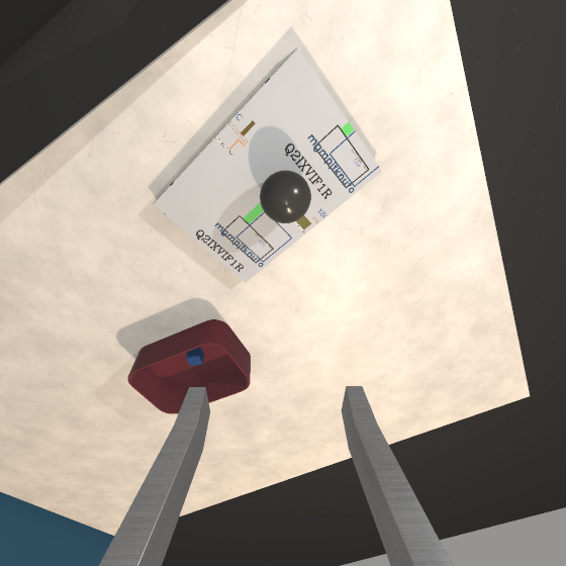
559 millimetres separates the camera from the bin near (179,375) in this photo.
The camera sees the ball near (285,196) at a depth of 320 millimetres.
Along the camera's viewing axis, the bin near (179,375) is 559 millimetres out.
